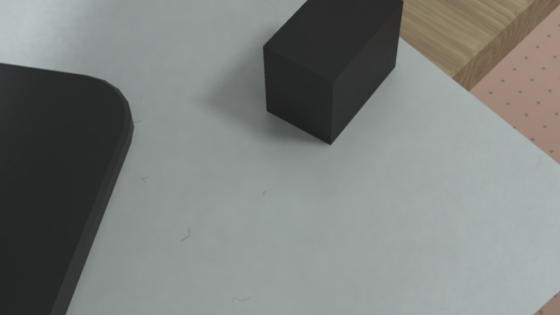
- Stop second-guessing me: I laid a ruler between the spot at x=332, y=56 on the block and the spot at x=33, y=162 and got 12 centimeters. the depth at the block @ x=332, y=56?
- 31.9 centimeters
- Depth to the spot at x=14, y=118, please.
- 34.2 centimeters
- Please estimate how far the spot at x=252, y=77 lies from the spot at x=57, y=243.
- 11 centimeters
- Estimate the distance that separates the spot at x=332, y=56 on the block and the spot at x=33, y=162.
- 12 centimeters
